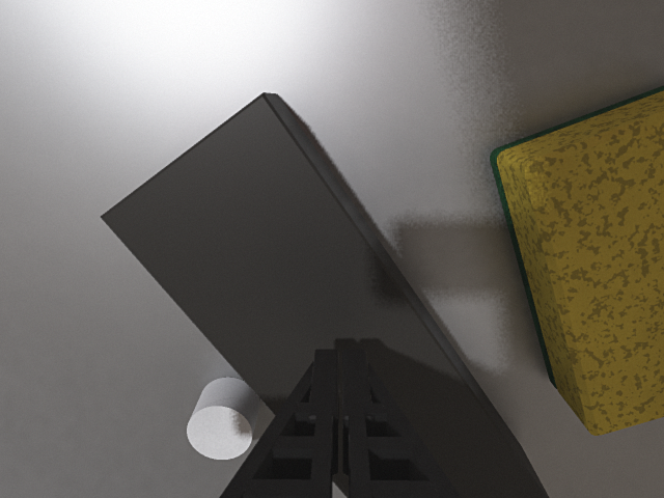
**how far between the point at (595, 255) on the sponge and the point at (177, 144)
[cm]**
13.4cm.

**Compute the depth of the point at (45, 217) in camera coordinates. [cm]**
15.9cm.

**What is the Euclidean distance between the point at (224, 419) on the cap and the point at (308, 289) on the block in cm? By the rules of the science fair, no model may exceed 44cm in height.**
6.7cm.

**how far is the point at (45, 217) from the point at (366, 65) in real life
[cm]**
12.2cm.

